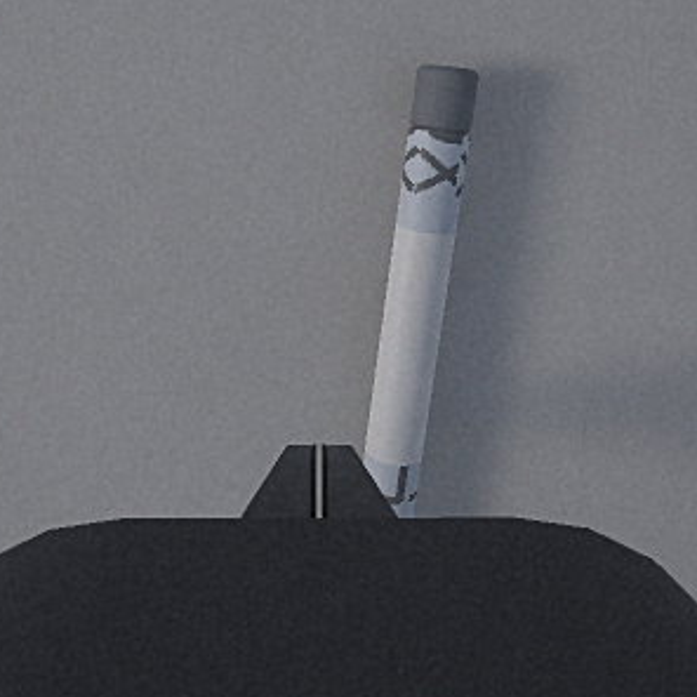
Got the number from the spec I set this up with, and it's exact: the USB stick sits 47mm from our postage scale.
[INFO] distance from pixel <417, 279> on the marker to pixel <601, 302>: 45mm
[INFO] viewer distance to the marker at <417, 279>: 160mm
